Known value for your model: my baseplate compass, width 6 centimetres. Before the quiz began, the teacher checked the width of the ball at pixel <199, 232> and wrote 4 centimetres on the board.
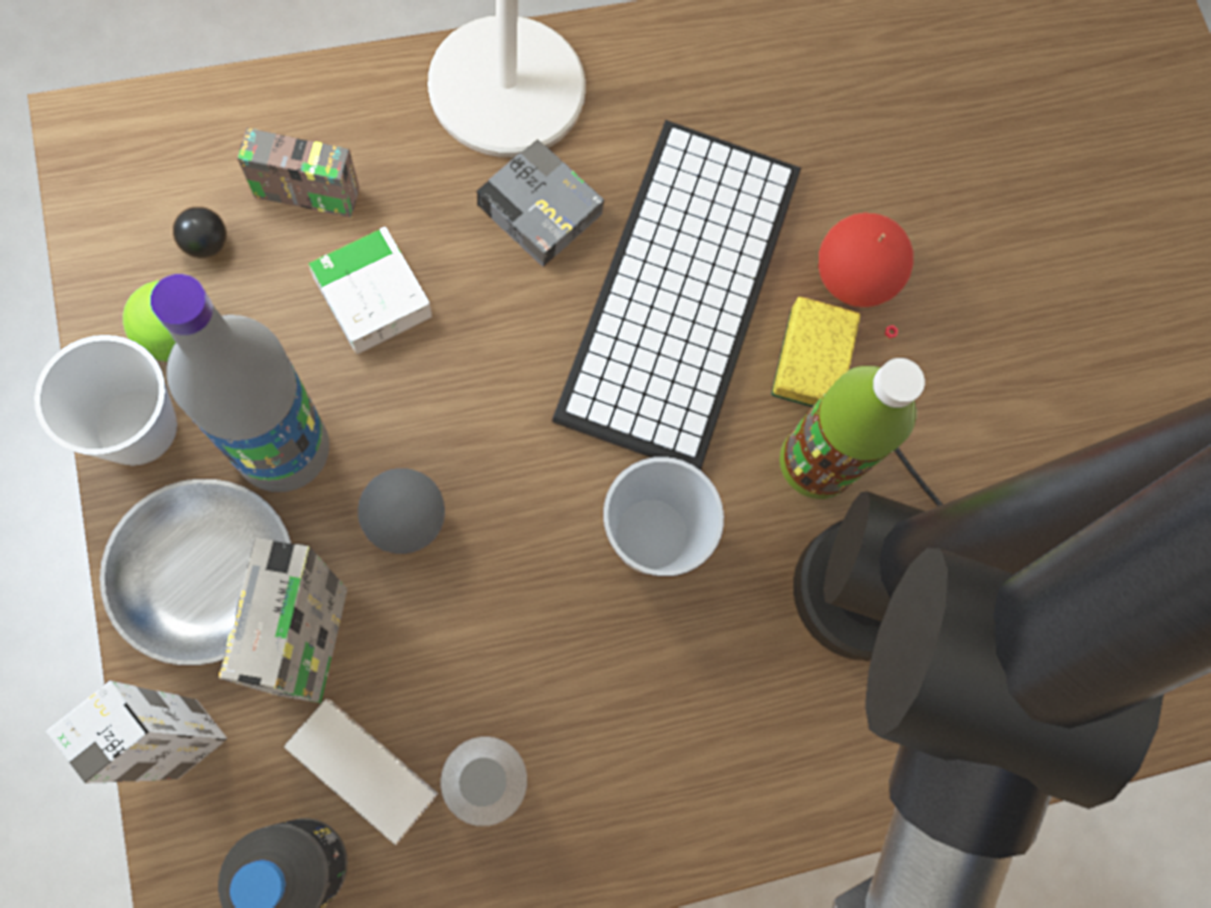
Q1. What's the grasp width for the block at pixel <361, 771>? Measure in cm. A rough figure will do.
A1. 4 centimetres

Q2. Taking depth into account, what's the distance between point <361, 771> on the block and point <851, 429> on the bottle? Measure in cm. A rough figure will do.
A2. I get 42 centimetres.

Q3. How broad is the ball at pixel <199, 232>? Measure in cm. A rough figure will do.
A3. The answer is 4 centimetres.

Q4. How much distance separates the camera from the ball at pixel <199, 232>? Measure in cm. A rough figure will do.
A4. 89 centimetres.

